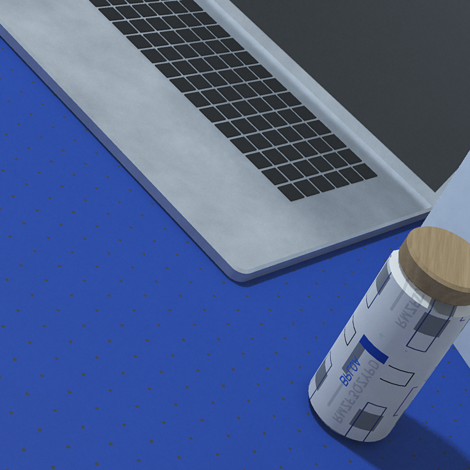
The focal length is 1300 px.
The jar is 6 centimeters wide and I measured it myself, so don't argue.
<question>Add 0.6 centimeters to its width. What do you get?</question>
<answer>That would be 6.6 centimeters.</answer>
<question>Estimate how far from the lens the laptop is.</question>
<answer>Depth: 108.7 centimeters.</answer>
